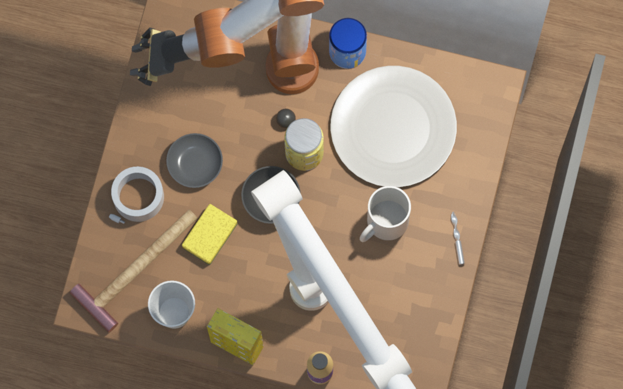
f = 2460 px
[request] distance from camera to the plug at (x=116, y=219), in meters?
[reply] 4.84
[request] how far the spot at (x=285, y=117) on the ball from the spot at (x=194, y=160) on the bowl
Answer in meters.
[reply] 0.2
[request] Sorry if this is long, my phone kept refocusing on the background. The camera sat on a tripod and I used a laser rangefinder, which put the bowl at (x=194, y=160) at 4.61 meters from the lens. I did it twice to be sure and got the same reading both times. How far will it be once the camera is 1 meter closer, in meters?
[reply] 3.61
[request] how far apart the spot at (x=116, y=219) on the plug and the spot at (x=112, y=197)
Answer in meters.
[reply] 0.05
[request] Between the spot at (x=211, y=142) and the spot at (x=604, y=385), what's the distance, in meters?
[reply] 1.07
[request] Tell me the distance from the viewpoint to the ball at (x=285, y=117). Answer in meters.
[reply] 4.59
